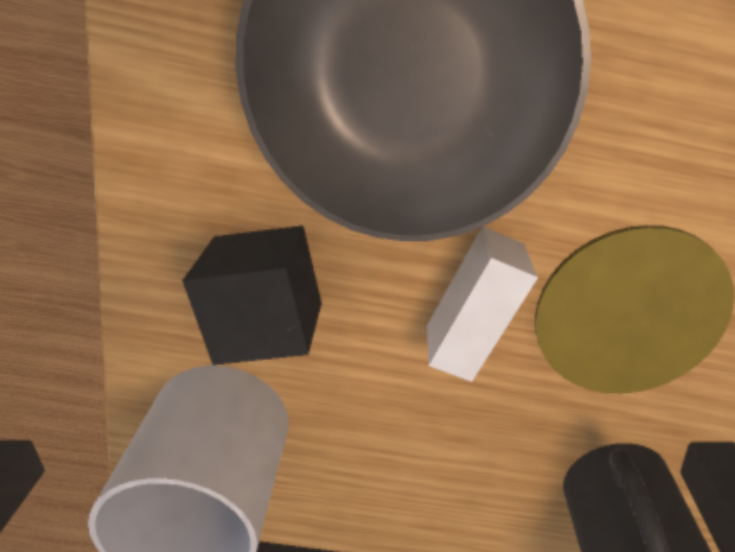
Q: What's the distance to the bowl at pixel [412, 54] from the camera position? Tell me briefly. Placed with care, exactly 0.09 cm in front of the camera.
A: That 0.09 cm doesn't fit this picture. I'd estimate 24.2 cm.
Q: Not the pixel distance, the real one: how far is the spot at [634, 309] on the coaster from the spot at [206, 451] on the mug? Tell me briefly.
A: About 22.7 cm apart.
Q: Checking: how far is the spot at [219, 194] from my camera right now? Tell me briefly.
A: Around 28.4 cm.
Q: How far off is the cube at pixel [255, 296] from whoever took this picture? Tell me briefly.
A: 25.6 cm or so.
